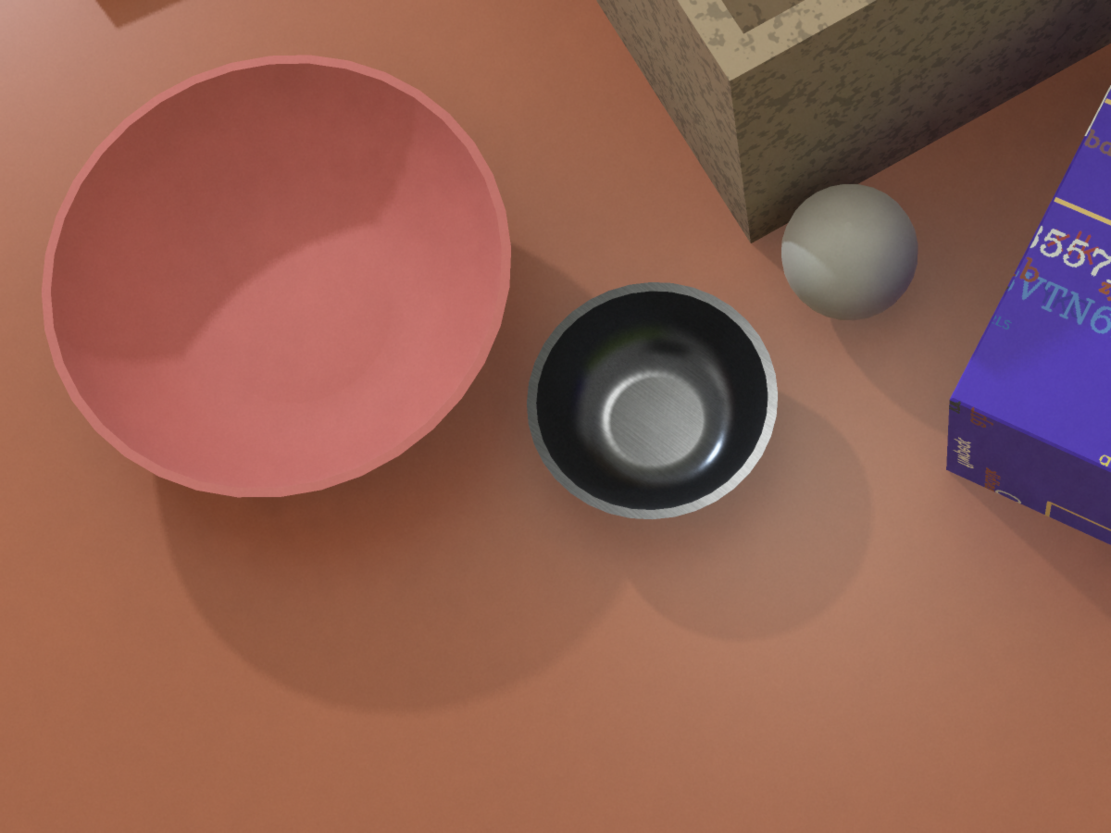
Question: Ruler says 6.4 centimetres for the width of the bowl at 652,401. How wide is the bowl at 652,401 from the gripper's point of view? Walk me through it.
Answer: Actual size ≈ 6.4 cm (from the question)
No estimate is needed, so the answer is 6.4 cm.
